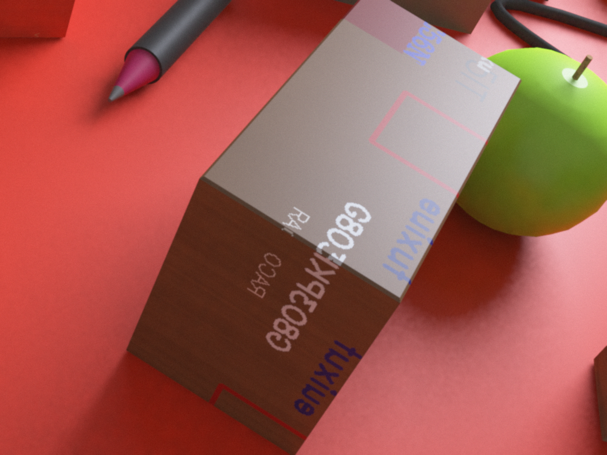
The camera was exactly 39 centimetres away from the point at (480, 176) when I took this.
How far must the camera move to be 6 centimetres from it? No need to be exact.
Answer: 33 centimetres
